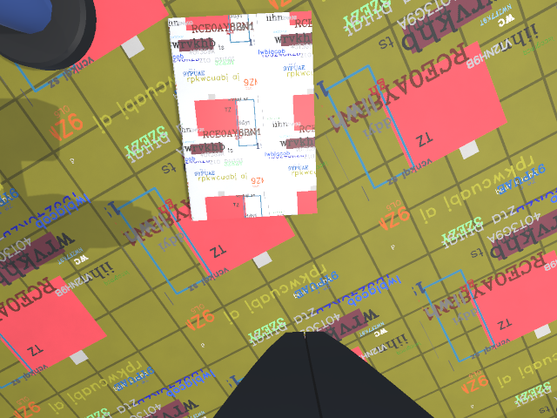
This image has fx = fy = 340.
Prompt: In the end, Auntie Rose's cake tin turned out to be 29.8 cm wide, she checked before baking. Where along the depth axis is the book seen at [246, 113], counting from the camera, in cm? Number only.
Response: 30.3

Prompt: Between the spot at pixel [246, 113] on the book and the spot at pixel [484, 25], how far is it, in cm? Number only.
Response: 22.1

